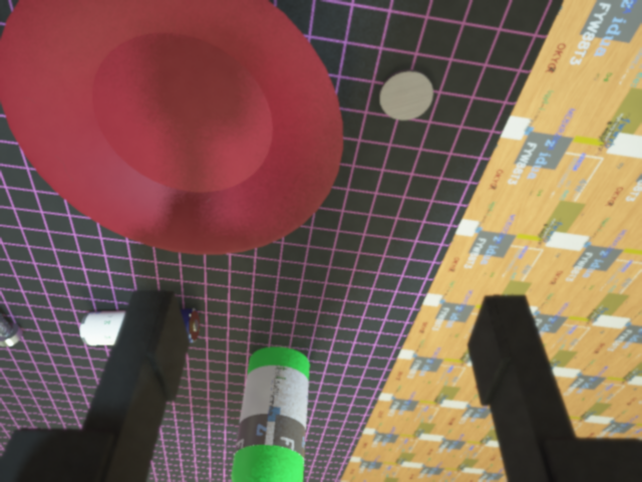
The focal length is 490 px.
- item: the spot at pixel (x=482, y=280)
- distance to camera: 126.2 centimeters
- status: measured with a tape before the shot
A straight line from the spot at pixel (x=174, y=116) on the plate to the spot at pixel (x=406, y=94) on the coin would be 10.2 centimeters long.
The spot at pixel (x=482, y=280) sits 126.2 centimeters from the camera.
